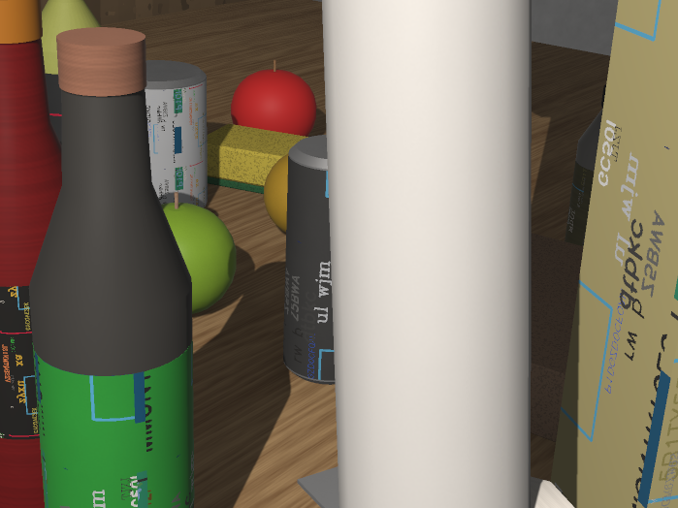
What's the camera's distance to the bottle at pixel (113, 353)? 15.3 inches.
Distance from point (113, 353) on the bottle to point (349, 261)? 6.4 inches.
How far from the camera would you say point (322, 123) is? 43.3 inches.
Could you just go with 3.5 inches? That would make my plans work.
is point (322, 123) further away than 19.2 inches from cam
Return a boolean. True
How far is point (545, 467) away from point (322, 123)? 23.9 inches.
